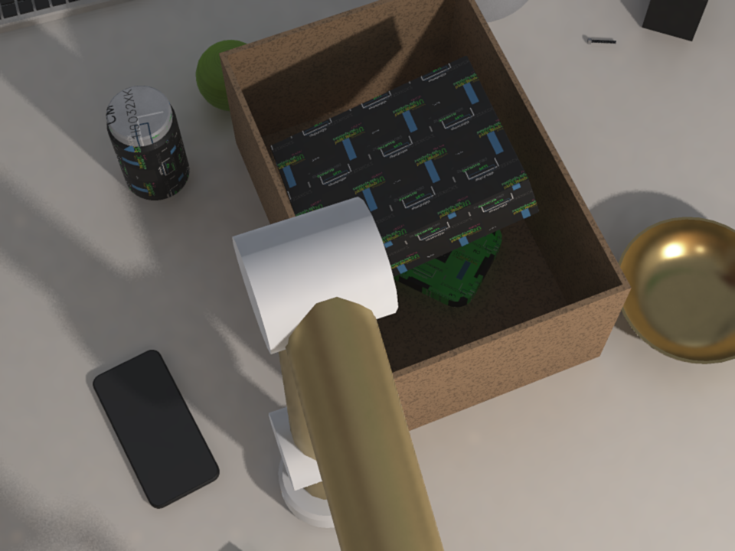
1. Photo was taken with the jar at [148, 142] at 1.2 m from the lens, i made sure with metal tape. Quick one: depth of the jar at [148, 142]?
1.2 m
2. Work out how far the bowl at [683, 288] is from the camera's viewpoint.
1.25 m
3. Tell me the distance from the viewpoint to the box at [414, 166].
1.11 m
